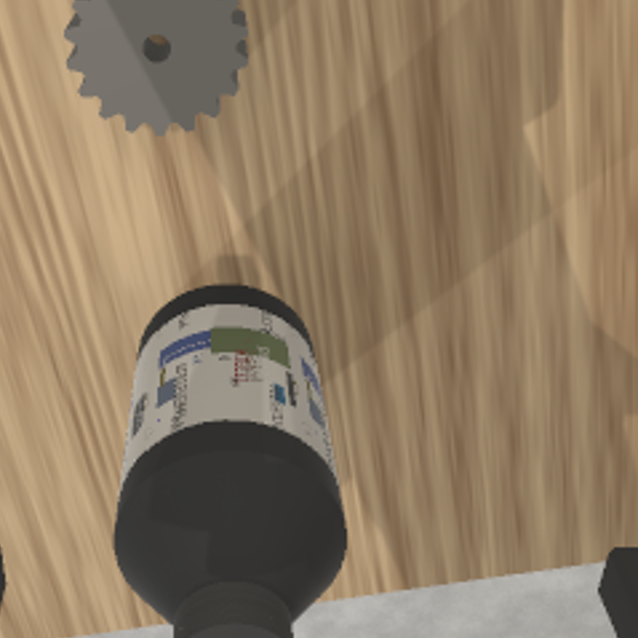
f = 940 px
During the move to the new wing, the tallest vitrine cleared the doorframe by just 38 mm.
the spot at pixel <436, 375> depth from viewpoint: 361 mm.
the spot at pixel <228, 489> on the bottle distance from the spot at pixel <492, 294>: 141 mm.
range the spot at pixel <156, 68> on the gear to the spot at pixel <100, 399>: 138 mm.
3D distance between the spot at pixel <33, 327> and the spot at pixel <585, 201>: 200 mm.
